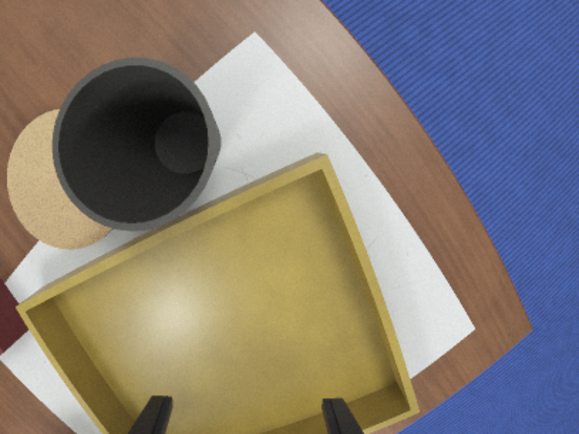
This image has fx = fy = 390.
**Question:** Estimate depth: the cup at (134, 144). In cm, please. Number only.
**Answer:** 20.5

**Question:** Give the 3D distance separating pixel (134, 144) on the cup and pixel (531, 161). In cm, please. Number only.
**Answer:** 142.2

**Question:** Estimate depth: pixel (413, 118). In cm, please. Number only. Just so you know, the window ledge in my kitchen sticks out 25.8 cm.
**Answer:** 25.2

